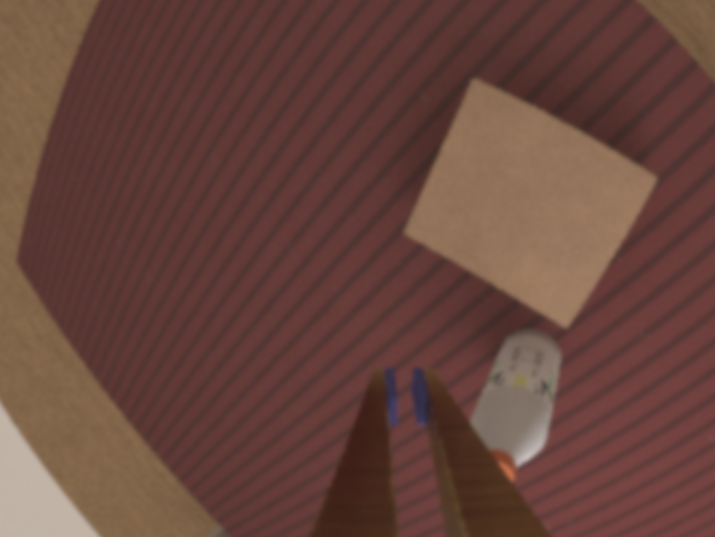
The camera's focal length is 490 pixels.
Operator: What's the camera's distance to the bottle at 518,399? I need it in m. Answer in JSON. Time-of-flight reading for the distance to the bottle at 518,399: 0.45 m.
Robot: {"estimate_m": 0.45}
